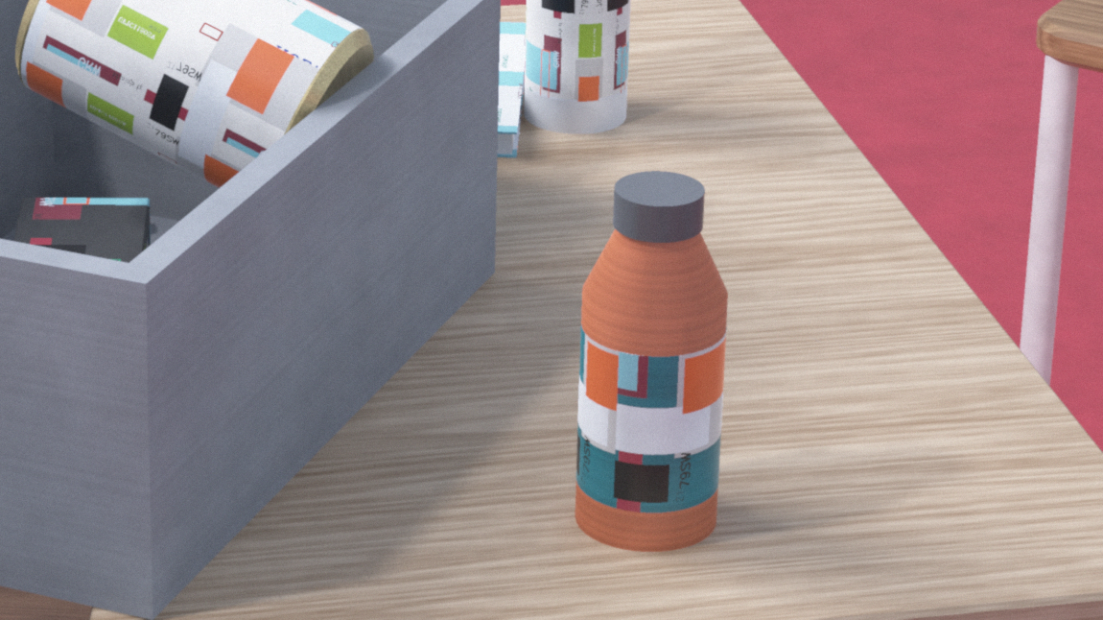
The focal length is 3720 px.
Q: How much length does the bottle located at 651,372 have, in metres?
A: 0.13 m
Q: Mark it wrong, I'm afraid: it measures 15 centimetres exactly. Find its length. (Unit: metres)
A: 0.15 m
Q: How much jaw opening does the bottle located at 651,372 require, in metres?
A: 0.06 m
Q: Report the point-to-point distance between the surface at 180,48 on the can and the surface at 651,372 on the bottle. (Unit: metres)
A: 0.24 m
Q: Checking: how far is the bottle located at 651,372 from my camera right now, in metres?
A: 1.42 m
